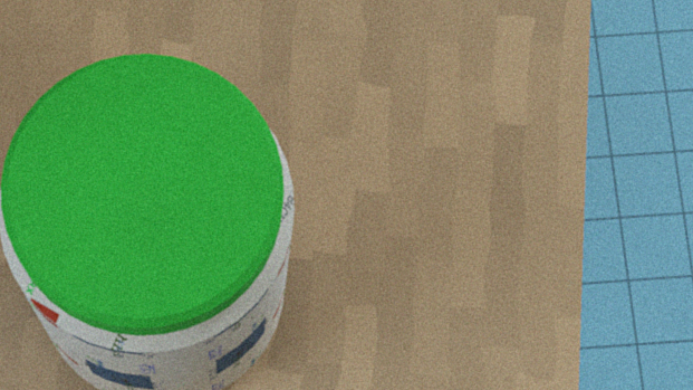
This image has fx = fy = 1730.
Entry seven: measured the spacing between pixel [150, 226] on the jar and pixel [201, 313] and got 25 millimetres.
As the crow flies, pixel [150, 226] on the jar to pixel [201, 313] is 25 millimetres.
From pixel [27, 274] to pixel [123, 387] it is 75 millimetres.
